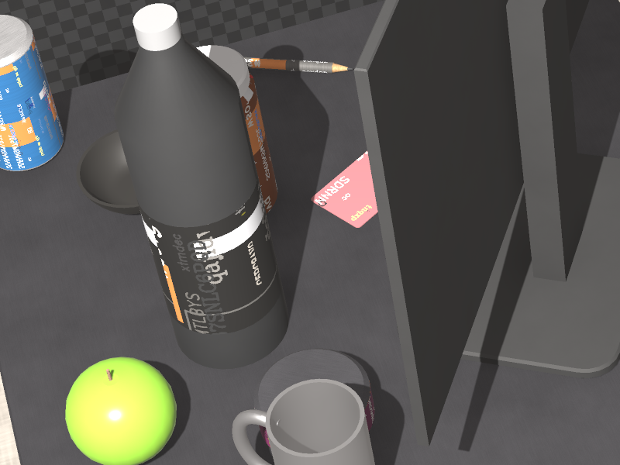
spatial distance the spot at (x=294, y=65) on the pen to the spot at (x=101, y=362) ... 1.3 feet
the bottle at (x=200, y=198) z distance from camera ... 5.1 feet
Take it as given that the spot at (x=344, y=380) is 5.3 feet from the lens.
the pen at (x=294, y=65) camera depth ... 6.2 feet
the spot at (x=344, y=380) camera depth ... 5.3 feet
